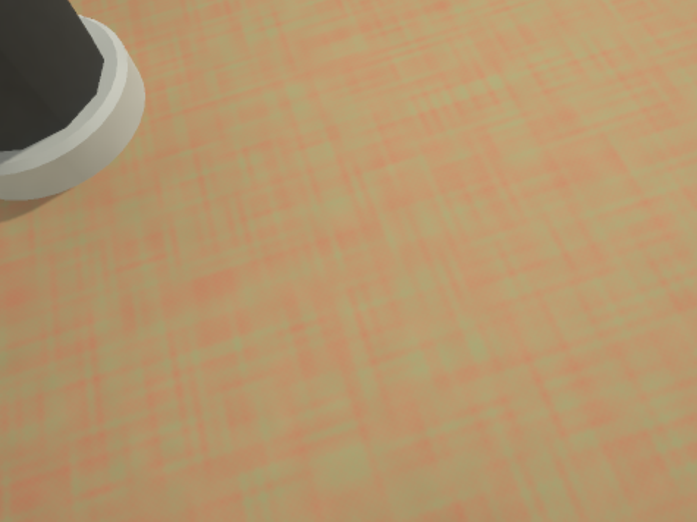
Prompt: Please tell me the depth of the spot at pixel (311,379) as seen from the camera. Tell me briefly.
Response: Along the camera's viewing axis, the spot at pixel (311,379) is 19 cm out.

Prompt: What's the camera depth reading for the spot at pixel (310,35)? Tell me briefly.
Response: The spot at pixel (310,35) has a depth from the camera of 26.5 cm.

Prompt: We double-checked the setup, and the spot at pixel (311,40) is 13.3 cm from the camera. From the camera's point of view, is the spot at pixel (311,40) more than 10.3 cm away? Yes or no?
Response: Yes.

